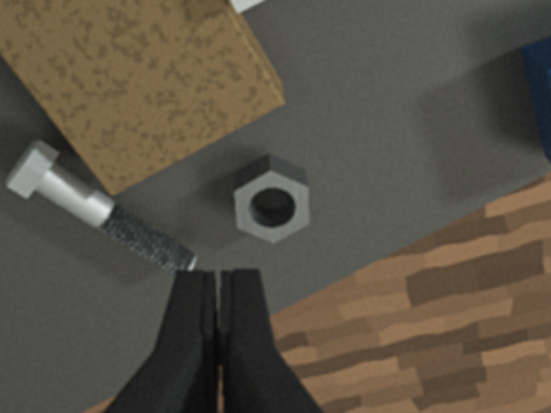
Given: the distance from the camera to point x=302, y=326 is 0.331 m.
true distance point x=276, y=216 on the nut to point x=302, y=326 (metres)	0.066
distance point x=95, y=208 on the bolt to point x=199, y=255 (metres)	0.053
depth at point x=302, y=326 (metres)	0.331
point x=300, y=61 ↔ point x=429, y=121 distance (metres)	0.057
